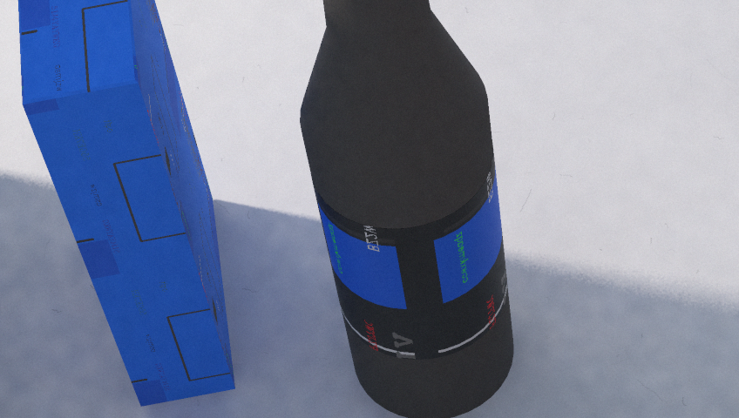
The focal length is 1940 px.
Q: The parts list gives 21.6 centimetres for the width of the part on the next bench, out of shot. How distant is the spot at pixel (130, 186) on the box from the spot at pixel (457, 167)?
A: approx. 10.7 centimetres
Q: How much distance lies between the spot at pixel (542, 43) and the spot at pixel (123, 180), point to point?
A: approx. 25 centimetres
